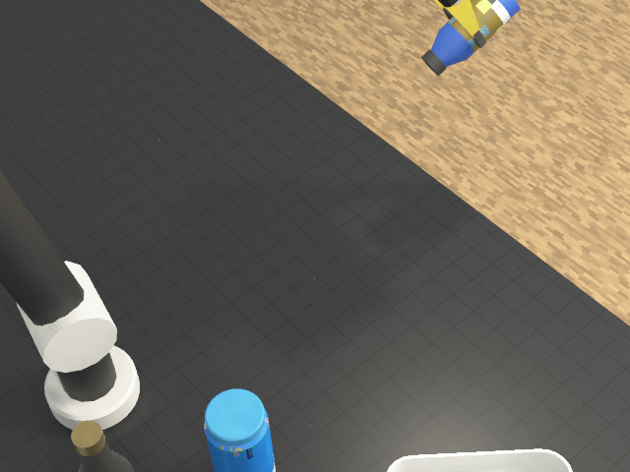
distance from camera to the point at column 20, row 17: 1.827 metres
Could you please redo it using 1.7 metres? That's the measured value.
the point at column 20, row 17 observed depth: 1.7 metres
